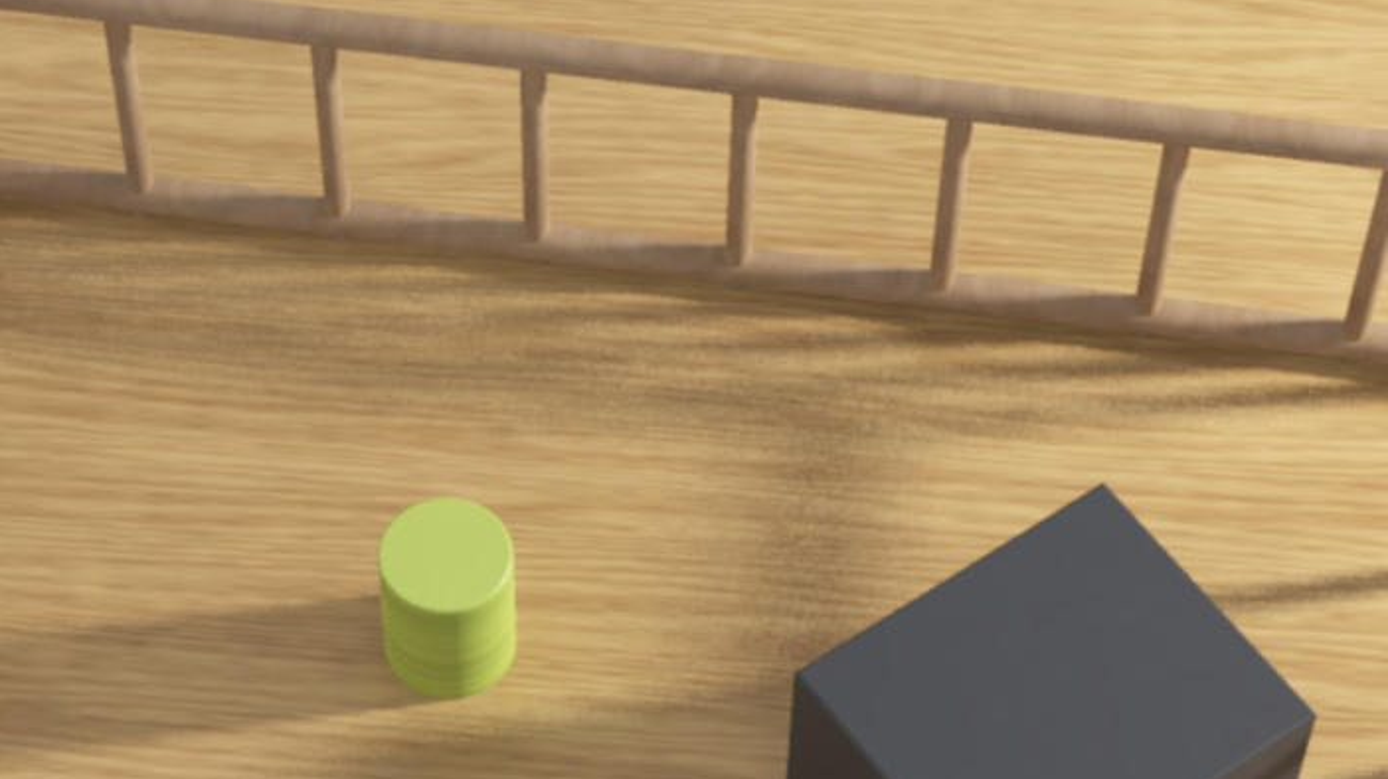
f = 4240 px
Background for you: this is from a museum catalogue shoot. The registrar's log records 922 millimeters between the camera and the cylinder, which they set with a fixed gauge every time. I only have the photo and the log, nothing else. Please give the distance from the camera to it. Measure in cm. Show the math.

Distance: about 92.2 cm (from the question)
No estimate is needed, so the answer is 92.2 cm.
